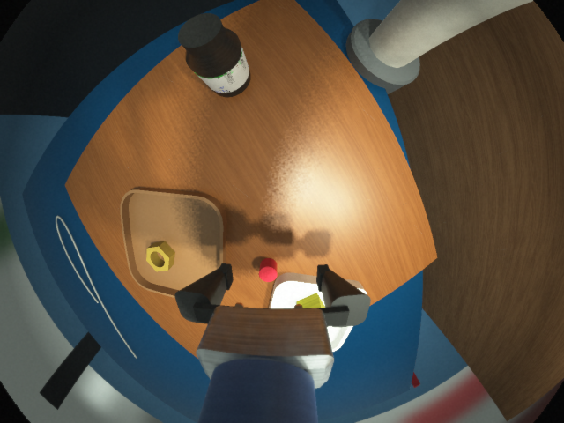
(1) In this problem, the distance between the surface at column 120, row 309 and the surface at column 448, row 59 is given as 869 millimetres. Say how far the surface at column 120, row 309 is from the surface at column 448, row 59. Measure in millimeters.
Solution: It's 869 millimetres.
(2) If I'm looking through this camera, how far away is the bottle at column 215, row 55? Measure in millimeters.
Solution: The depth is 124 millimetres.
